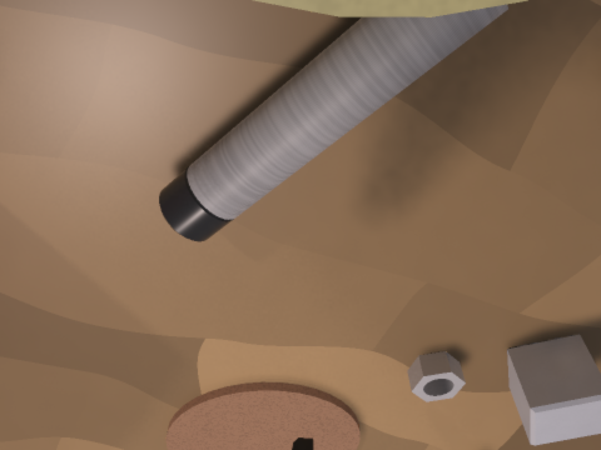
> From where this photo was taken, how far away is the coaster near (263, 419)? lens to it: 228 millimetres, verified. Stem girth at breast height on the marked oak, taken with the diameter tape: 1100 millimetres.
228 millimetres
